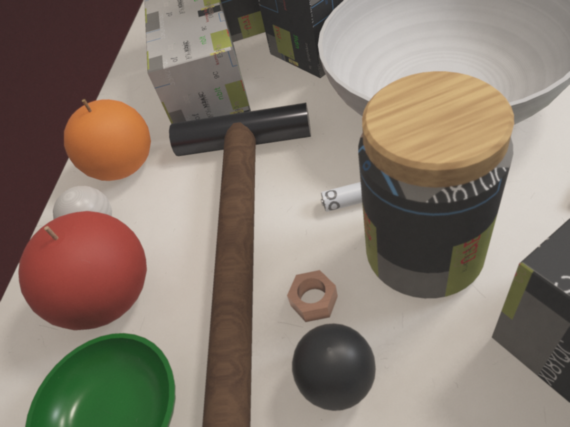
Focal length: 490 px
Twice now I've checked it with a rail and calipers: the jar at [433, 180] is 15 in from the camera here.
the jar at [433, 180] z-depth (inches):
15
